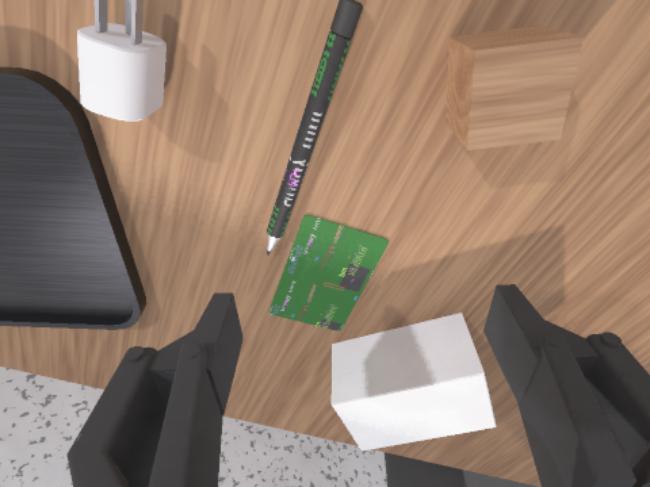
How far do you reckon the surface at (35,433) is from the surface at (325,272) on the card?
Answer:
Between the surface at (325,272) on the card and the surface at (35,433), the distance is 19.4 inches.
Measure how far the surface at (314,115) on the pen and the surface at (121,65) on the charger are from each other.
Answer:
Straight-line distance, the surface at (314,115) on the pen to the surface at (121,65) on the charger: 3.1 inches.
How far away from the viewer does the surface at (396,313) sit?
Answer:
The surface at (396,313) sits 10.3 inches from the camera.
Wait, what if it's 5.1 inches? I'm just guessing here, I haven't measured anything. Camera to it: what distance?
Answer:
In camera coordinates, the surface at (396,313) has a depth of 10.3 inches.
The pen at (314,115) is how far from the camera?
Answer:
In camera coordinates, the pen at (314,115) has a depth of 6.9 inches.
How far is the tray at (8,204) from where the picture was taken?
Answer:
The depth of the tray at (8,204) is 8.5 inches.
